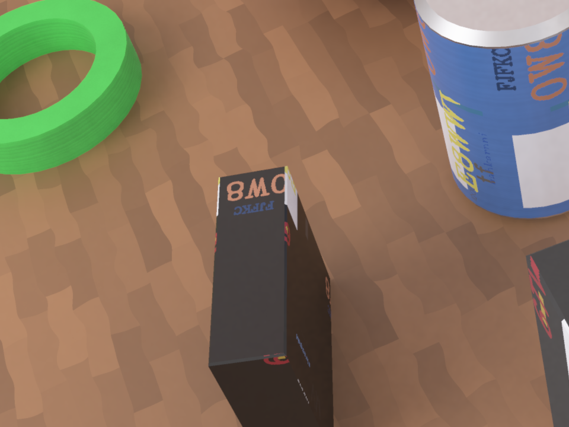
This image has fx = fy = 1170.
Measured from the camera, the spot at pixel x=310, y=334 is 45.3 cm away.
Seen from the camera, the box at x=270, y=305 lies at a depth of 41.8 cm.
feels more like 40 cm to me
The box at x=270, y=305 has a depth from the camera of 41.8 cm.
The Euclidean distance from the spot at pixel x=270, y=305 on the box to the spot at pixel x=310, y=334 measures 4 cm.
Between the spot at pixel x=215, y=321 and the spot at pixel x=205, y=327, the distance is 9.9 cm.
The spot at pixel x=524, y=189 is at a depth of 49.1 cm.
